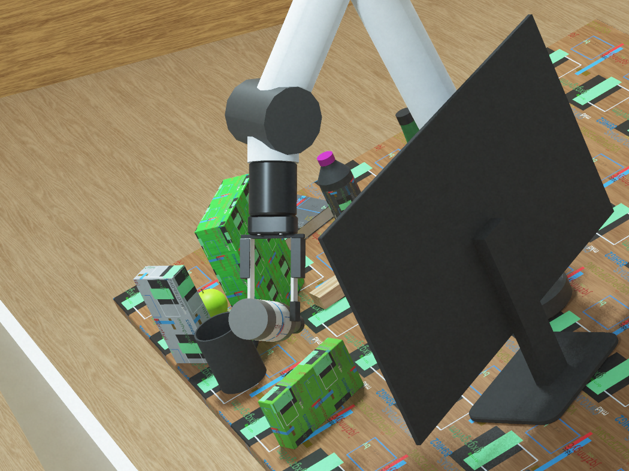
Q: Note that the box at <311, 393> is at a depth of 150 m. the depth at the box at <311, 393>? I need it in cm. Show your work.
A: 150 m can't be right, so I'll go by the picture.
Physical size ≈ 17.7 cm
Edge pixels: (271, 429), (350, 357)
Apparent size = √((350 − 271)² + (429 − 357)²) = 107 px
Focal length ≈ 2690 px
Distance from the camera = focal length × physical size ÷ apparent size = 2690 × 17.7 ÷ 107 = 445.0 cm
